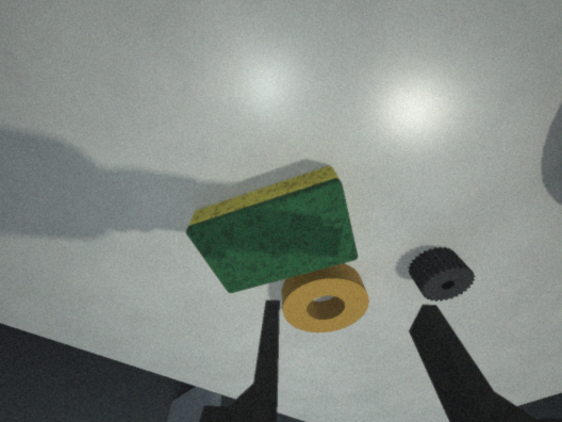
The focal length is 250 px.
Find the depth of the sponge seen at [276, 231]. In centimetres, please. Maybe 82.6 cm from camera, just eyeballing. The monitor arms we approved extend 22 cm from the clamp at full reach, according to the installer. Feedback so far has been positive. Maybe 15.2 centimetres.
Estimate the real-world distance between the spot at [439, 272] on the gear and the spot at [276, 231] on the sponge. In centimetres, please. approx 12.7 centimetres
